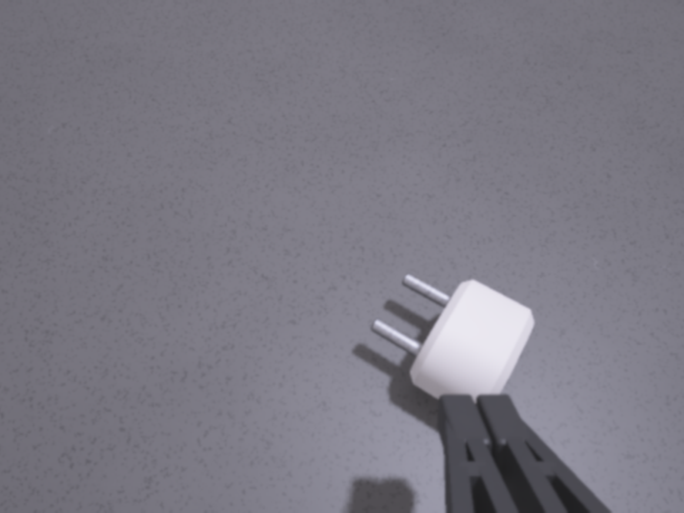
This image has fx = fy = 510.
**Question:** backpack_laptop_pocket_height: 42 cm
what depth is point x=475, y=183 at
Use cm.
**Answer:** 20.3

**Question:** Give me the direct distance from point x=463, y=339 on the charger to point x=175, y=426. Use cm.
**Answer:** 8.3

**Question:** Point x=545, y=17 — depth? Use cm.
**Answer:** 27.3

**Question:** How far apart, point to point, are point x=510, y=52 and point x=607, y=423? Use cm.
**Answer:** 17.9

